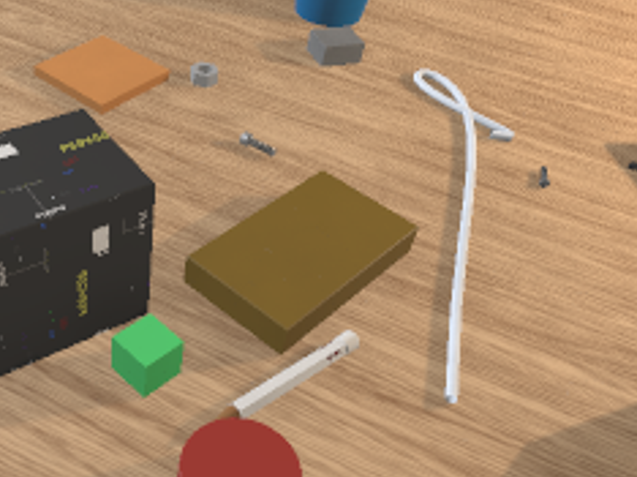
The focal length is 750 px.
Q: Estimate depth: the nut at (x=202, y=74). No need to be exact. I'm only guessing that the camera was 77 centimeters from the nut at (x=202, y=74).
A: About 58 centimeters.
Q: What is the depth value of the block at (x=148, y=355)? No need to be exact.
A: About 35 centimeters.
